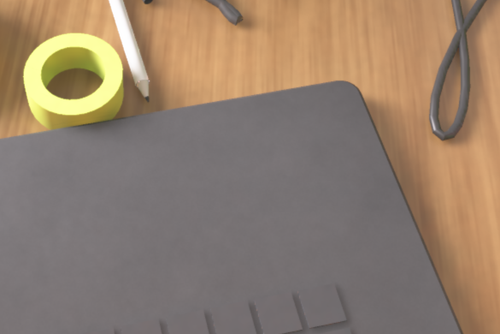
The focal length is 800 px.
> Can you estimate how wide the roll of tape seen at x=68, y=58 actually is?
4.7 cm
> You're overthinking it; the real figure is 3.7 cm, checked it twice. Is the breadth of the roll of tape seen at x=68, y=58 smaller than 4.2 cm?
yes
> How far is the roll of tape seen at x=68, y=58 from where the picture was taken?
32.4 cm
